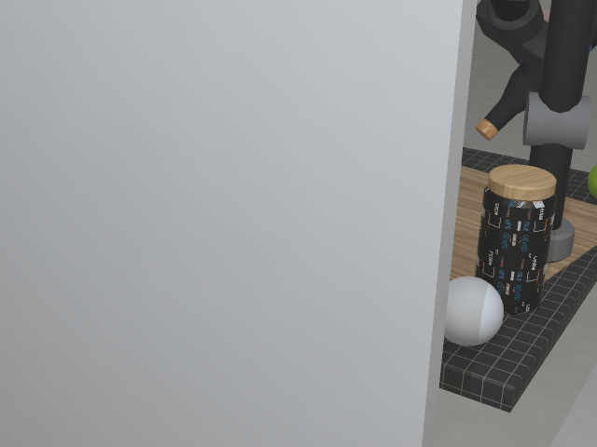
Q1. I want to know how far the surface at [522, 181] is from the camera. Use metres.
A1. Estimated at 0.821 meters.

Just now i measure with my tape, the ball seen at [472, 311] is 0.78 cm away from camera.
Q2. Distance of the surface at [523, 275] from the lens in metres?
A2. 0.842 meters or so.

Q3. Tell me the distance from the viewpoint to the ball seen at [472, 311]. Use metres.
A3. That 0.78 cm doesn't fit this picture. I'd estimate 0.779 meters.

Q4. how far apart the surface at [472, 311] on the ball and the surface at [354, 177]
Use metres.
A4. About 0.339 meters apart.

